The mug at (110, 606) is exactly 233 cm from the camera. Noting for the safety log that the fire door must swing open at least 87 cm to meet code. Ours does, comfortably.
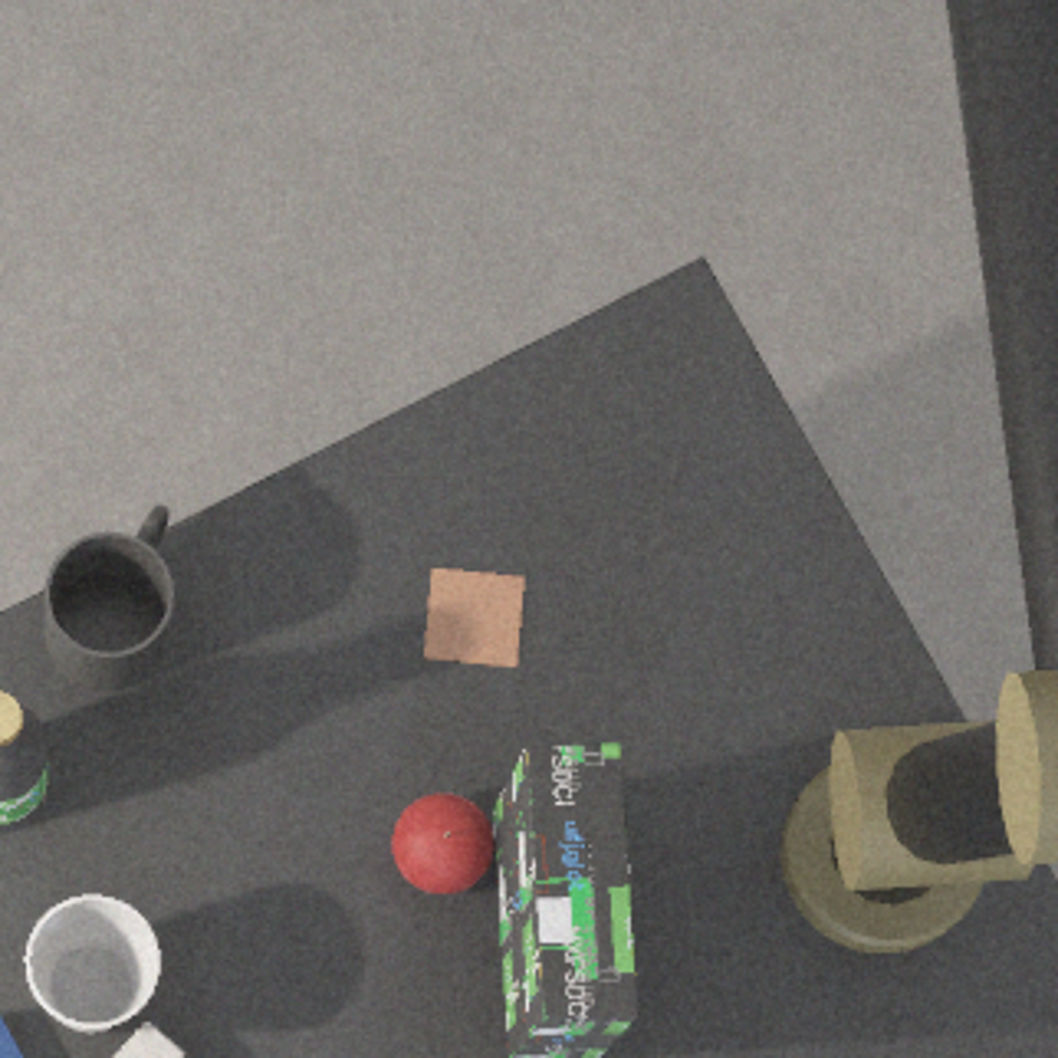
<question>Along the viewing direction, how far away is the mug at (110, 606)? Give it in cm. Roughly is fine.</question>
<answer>233</answer>
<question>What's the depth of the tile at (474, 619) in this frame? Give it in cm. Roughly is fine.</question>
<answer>233</answer>
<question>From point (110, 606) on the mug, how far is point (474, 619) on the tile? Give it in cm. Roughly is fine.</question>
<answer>18</answer>
